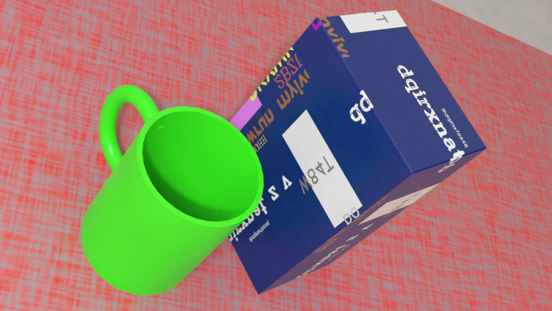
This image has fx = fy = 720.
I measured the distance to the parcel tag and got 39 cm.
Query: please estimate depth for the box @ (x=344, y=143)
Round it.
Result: 38 cm.
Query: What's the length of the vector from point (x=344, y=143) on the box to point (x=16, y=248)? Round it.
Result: 19 cm.
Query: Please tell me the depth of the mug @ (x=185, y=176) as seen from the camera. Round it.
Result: 44 cm.
